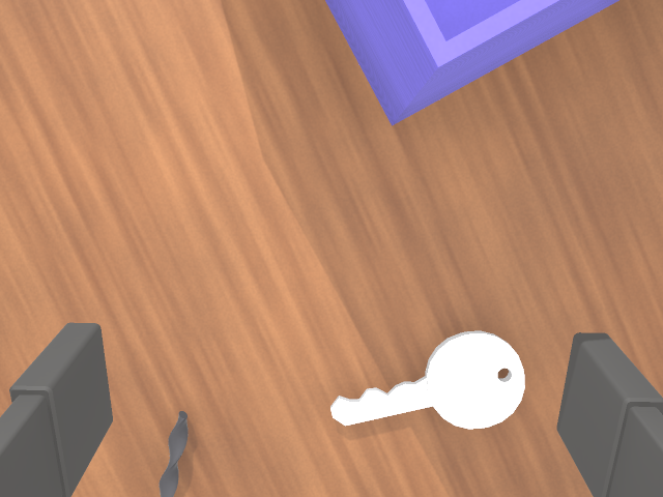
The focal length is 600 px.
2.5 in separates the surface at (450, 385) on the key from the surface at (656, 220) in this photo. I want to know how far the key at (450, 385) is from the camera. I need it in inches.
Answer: About 5.7 in.
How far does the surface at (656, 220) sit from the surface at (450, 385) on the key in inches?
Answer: 2.5 in.
